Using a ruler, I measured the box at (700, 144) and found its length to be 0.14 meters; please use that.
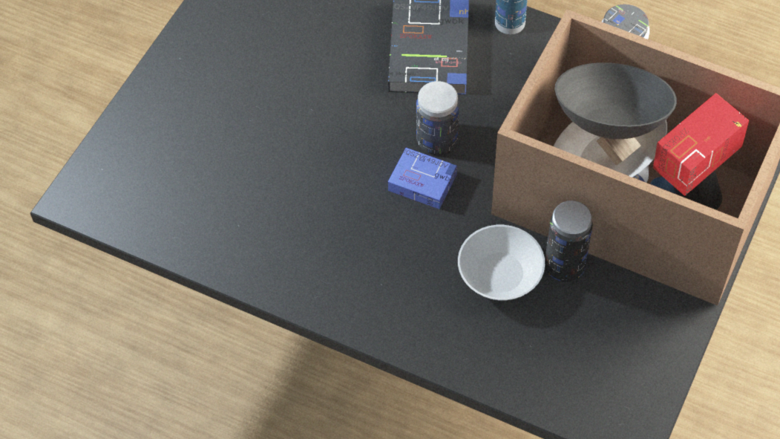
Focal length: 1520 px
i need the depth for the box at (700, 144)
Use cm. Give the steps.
True span = 14.0 cm (given)
Edges: (663, 176), (737, 111)
Span in pixels = sqrt((737 - 663)**2 + (176 - 111)**2) = 98 px
Distance from the camera = focal length * true span / span in pixels = 1520 * 14.0 / 98 = 217.1 cm
